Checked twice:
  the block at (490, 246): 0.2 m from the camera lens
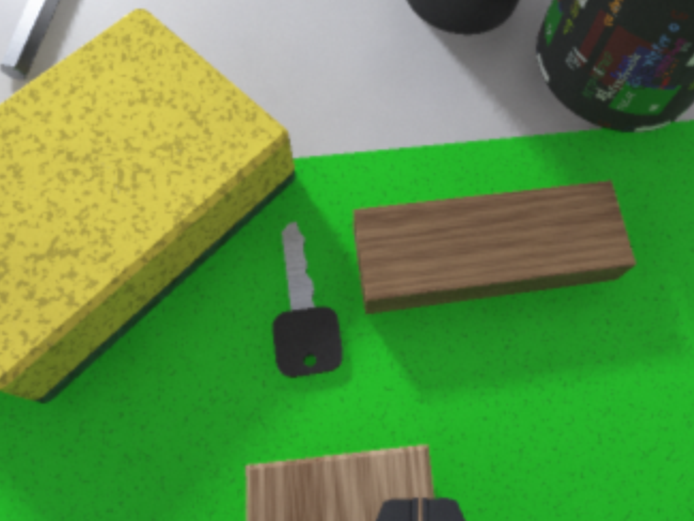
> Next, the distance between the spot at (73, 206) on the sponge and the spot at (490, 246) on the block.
0.12 m
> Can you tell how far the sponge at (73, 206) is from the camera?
0.19 m
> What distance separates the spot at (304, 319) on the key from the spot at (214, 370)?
0.031 m
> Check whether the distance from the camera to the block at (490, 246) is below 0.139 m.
no
